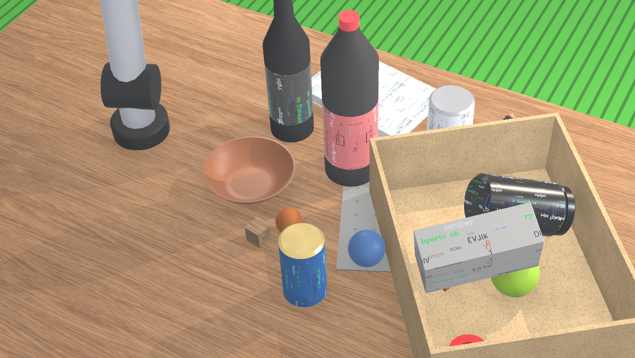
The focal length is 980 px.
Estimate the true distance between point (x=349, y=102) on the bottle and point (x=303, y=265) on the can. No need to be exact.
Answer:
0.3m.
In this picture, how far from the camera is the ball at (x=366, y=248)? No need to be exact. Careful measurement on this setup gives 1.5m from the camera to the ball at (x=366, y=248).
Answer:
1.5m.
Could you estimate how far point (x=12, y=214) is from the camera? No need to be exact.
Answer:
1.6m.
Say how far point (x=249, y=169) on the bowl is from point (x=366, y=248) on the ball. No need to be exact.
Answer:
0.3m.
